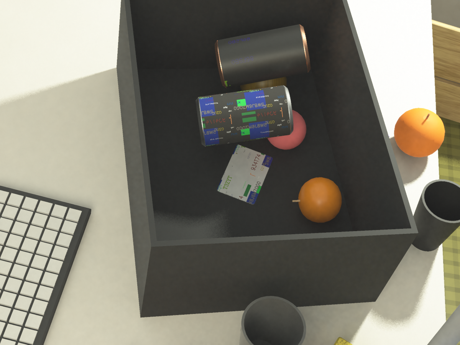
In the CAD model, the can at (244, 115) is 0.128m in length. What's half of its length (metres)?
0.064 meters
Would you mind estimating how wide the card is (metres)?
0.057 meters
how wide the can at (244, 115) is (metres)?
0.068 meters
